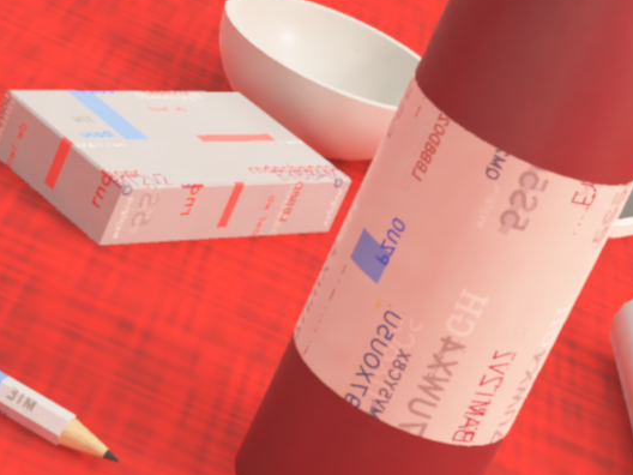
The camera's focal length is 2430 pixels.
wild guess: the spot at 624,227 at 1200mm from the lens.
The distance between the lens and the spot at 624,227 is 900mm.
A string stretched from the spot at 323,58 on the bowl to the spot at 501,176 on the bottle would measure 336mm.
